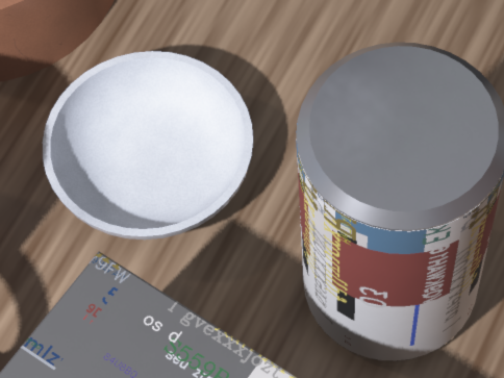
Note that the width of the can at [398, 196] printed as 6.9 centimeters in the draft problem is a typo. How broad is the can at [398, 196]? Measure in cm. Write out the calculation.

Distance from the camera: about 45.6 cm
Endpoints: (298, 178), (492, 223)
Size in pixels = sqrt((492 - 298)^2 + (223 - 178)^2) = 199 px
Focal length: about 1440 px
Physical size = distance from the camera * size in pixels / focal length = 45.6 * 199 / 1440 = 6.3 cm
